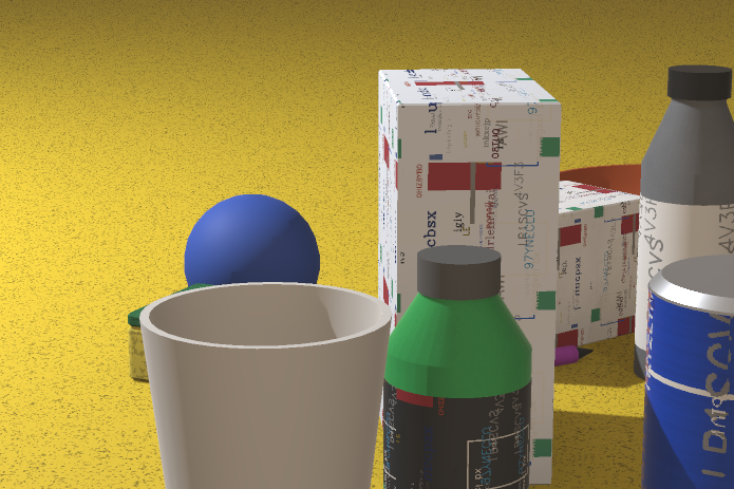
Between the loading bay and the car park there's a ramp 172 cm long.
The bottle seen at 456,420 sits 62 cm from the camera.
